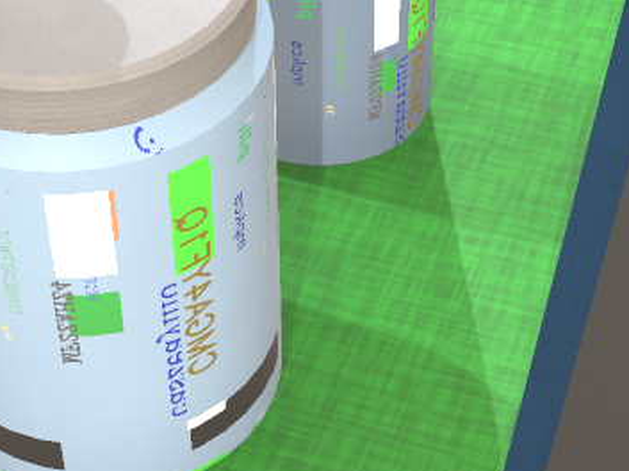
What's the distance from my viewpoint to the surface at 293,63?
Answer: 0.491 m
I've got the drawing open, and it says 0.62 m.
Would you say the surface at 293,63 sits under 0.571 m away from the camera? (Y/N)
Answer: N
